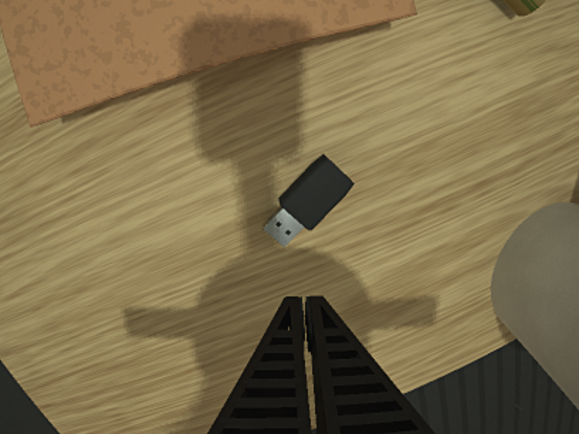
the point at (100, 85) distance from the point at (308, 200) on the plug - 8.7 centimetres
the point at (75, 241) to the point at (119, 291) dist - 2.9 centimetres
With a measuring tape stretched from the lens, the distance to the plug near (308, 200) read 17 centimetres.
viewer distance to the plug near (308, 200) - 17 centimetres
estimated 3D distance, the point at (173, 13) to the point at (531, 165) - 16 centimetres
